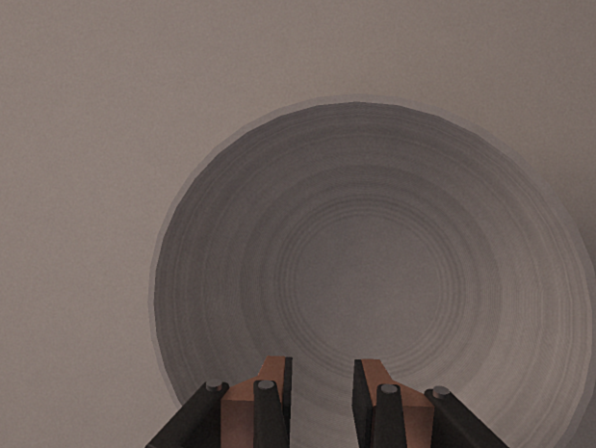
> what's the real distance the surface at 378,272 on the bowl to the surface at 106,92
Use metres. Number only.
0.184
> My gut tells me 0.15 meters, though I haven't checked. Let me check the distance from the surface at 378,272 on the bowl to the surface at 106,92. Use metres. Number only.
0.184
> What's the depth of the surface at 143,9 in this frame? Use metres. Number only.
0.264
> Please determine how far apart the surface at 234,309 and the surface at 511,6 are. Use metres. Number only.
0.195
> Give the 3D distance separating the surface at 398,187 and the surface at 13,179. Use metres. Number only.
0.237
